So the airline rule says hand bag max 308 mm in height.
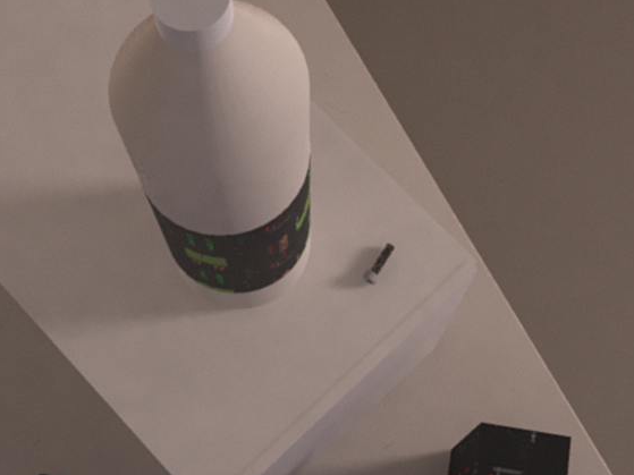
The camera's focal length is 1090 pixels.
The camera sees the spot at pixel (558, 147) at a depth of 1876 mm.
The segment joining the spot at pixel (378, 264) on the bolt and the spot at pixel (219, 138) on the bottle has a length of 258 mm.
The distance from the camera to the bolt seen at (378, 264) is 687 mm.
